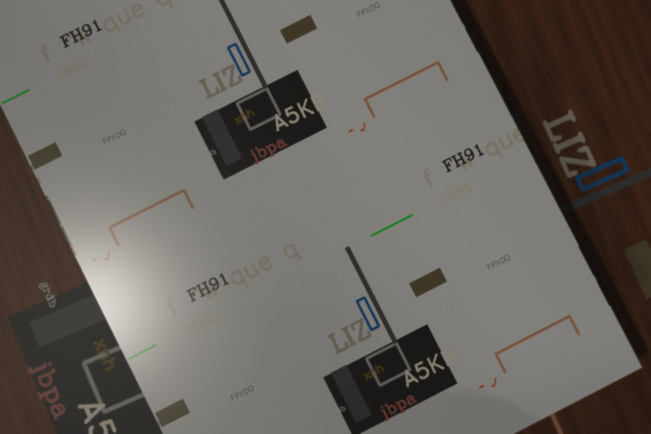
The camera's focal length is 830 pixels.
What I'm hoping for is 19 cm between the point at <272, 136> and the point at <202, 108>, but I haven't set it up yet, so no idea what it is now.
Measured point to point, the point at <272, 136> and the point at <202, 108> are 2.7 cm apart.
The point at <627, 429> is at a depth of 32.4 cm.
